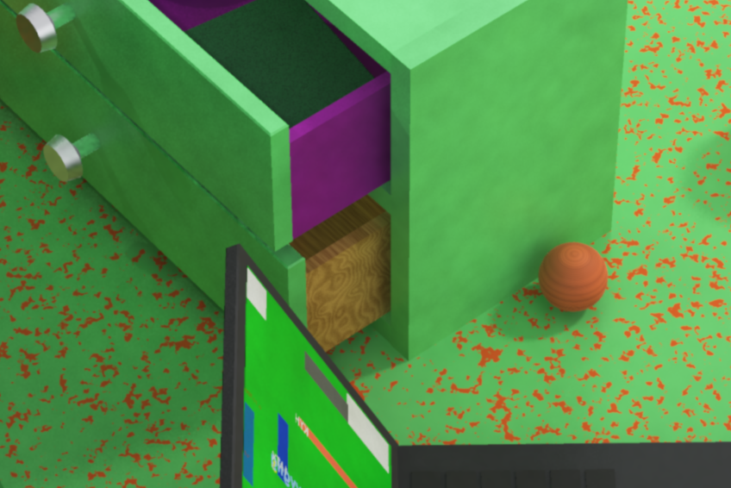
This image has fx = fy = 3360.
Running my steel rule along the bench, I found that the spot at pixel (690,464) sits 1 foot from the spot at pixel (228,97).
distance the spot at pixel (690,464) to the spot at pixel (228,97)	1 foot
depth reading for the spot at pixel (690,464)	6 feet
